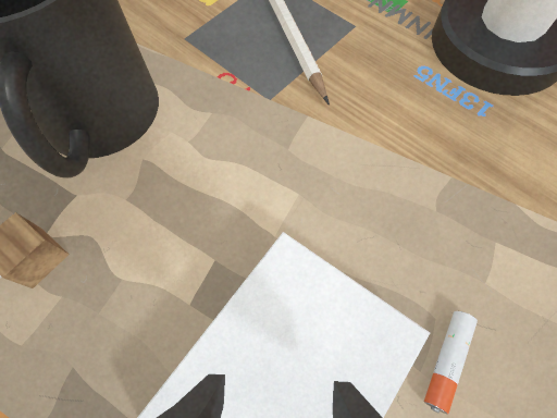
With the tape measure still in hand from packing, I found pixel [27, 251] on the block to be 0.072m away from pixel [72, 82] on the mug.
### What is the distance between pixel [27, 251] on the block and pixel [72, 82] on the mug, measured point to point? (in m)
Straight line: 0.072m.

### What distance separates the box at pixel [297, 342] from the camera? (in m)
The camera is 0.136m from the box at pixel [297, 342].

